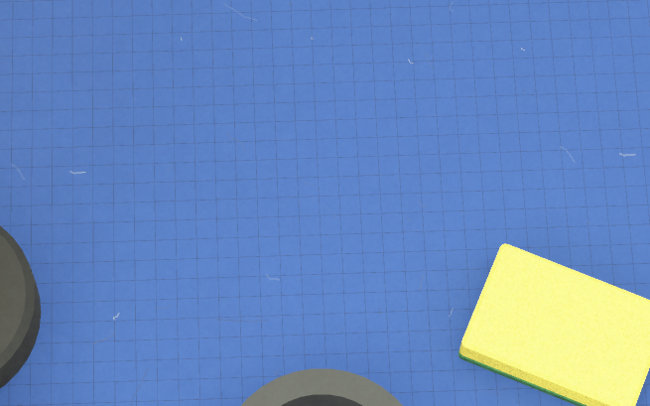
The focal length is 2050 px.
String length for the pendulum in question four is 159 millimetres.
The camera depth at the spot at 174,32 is 1092 millimetres.
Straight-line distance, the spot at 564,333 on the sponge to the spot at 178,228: 205 millimetres.
